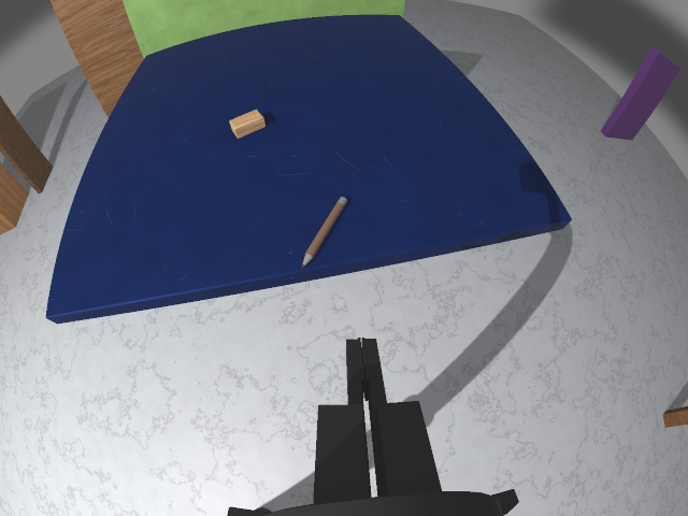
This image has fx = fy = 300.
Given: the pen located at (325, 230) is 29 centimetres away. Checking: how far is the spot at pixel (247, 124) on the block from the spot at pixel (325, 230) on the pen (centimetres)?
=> 19.3
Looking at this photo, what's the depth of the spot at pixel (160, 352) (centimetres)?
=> 95.9
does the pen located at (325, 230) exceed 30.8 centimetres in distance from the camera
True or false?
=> False
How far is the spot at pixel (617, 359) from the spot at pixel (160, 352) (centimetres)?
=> 194
